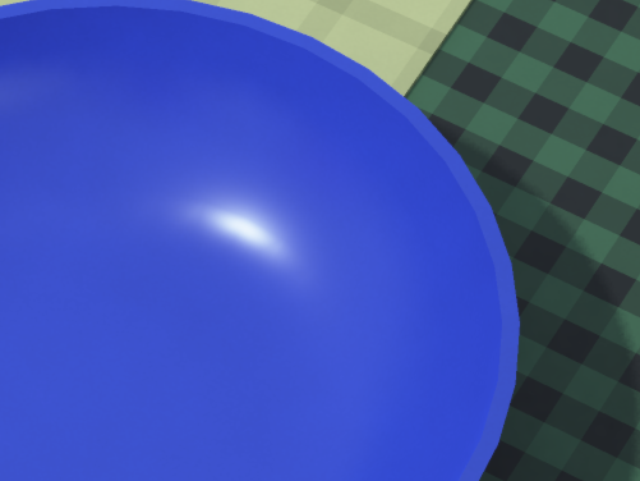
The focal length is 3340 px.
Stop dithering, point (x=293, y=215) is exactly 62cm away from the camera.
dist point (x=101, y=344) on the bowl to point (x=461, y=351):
7cm
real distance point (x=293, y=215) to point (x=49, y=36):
6cm
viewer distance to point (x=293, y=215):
62cm
